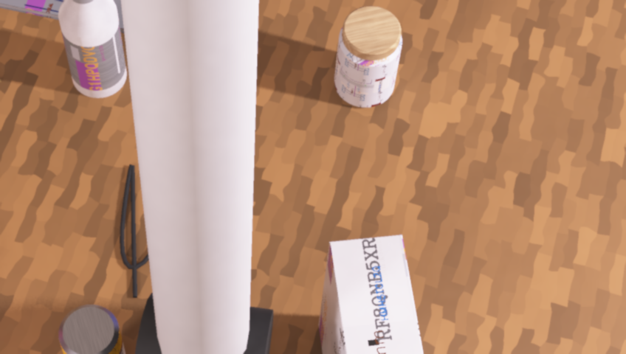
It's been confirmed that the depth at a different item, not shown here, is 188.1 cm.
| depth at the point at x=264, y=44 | 143.4 cm. |
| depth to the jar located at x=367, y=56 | 131.1 cm. |
